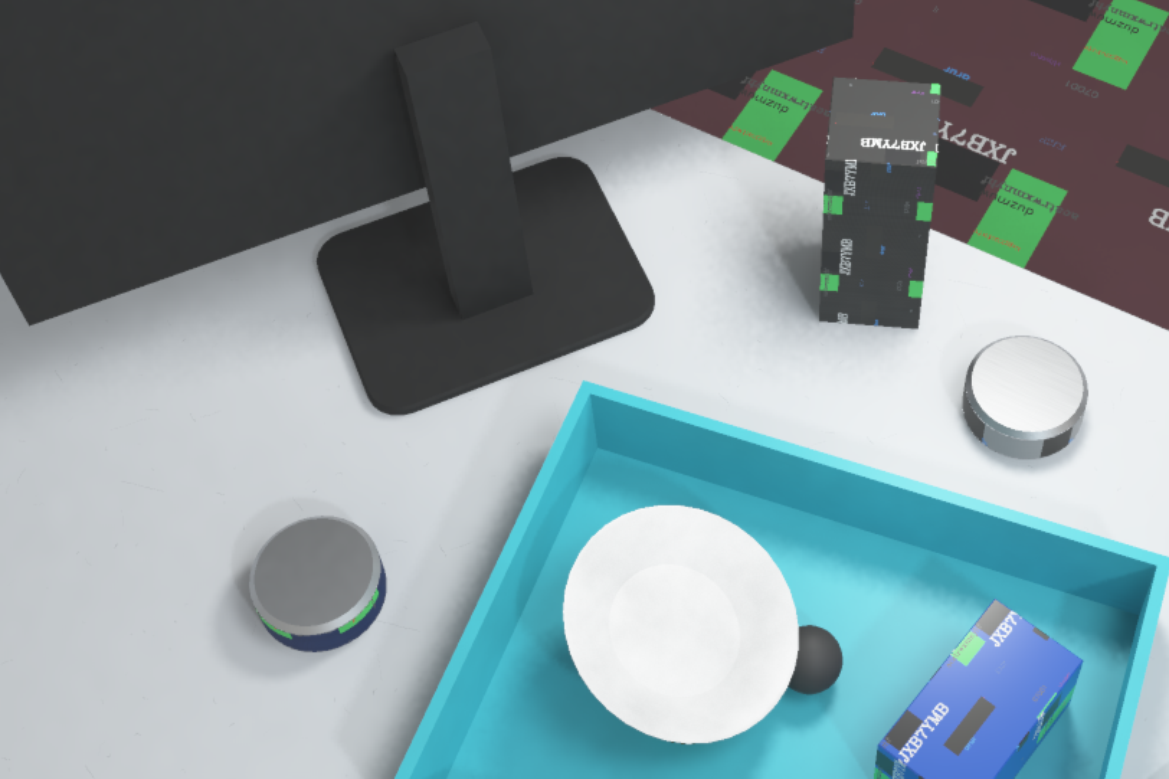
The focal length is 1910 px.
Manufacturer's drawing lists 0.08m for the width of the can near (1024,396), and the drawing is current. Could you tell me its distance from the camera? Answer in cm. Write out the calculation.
Physical span = 8.0 cm (given)
Opposite edges: (965, 385), (1084, 409)
Span in the image = √((1084 - 965)² + (409 - 385)²) = 121 px
Distance from the camera = focal length × physical span / span in the image = 1910 × 8.0 / 121 = 126.3 cm
